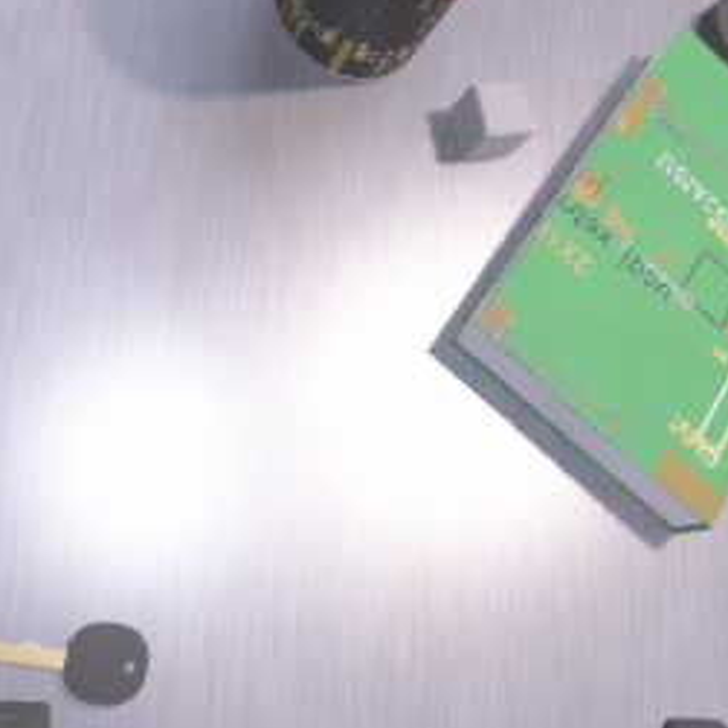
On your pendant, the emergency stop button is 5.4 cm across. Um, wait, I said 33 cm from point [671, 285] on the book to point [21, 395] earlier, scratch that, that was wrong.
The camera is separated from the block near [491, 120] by 42.2 cm.
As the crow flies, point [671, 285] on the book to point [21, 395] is 26.6 cm.
